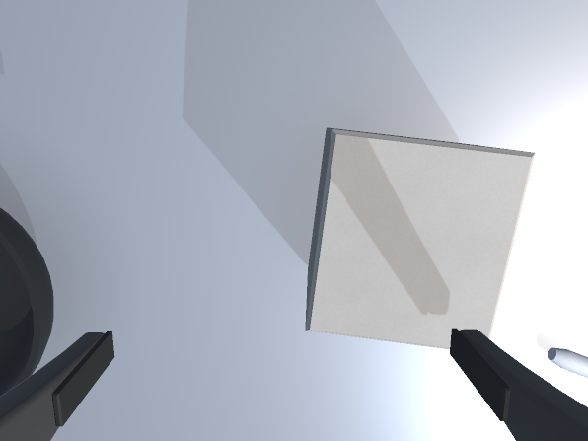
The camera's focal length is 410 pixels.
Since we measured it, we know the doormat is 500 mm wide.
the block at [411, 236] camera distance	134 mm.
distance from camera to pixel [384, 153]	128 mm.
